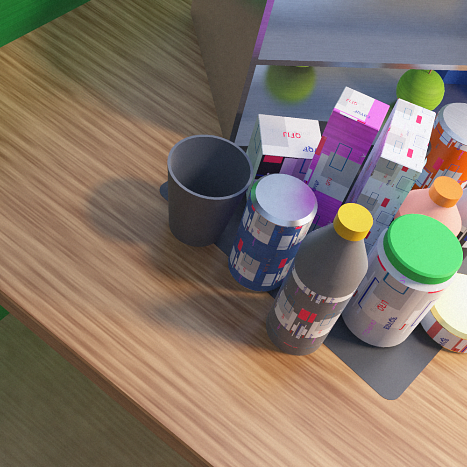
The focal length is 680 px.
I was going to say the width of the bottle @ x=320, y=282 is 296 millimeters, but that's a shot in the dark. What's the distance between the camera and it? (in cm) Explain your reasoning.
True size: about 6.1 cm
Edge pixels: (293, 260), (351, 296)
Size in the image = sqrt((351 - 293)^2 + (296 - 260)^2) = 68 px
Depth = focal length * true size / size in the image = 680 * 6.1 / 68 = 61.0 cm
